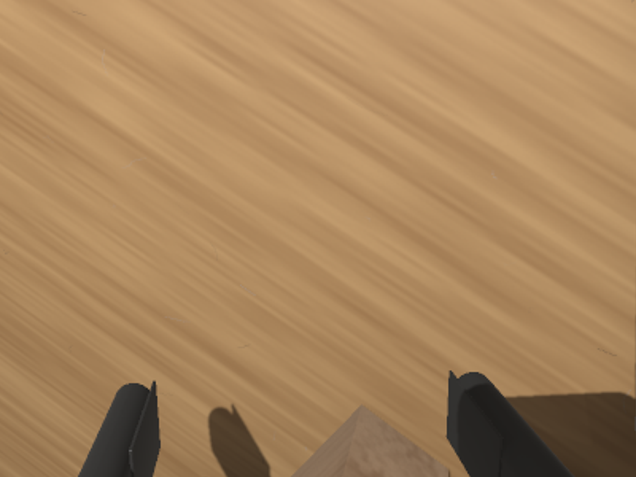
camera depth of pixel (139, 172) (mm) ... 153
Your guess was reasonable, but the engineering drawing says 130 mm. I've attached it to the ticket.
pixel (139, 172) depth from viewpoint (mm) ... 130
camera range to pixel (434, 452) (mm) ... 138
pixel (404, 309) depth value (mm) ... 127
